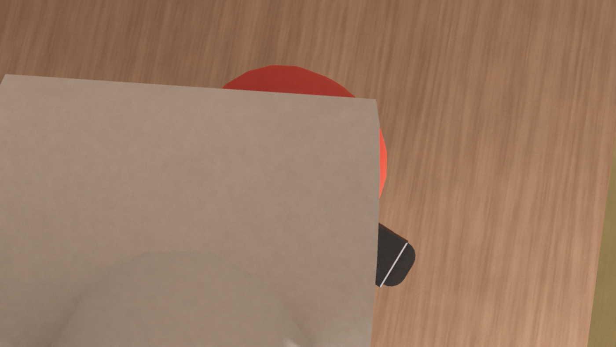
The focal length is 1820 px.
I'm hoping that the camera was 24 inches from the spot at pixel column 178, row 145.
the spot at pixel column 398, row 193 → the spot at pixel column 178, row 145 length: 24 inches
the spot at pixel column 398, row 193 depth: 43 inches
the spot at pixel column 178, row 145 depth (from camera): 19 inches
